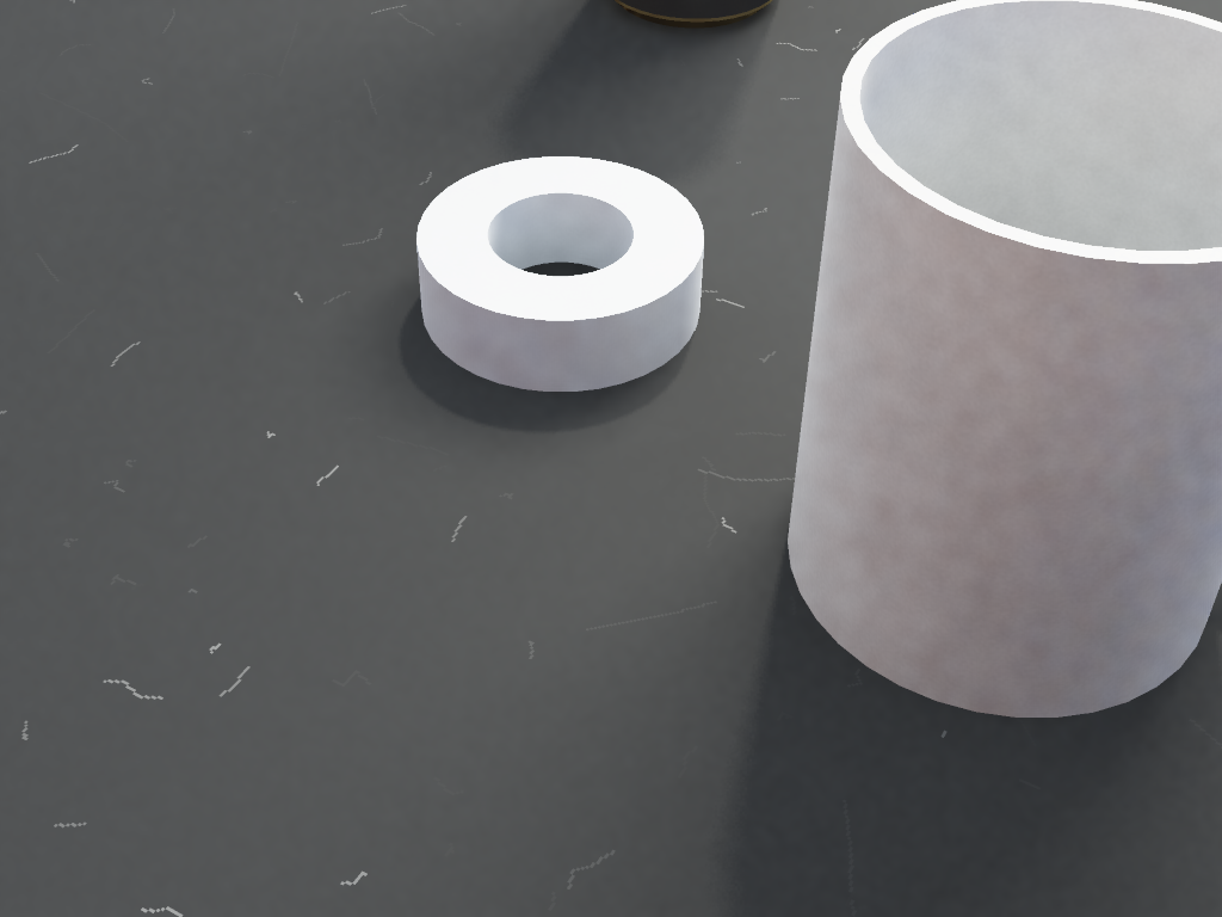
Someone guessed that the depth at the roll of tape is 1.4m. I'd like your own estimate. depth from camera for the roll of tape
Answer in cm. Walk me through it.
Actual size ~ 6.0 cm
Opposite edges: (419, 274), (701, 274)
Apparent size = 701 - 419 = 282 px
Focal length ~ 1680 px
Depth = focal length * actual size / apparent size = 1680 * 6.0 / 282 = 35.7 cm
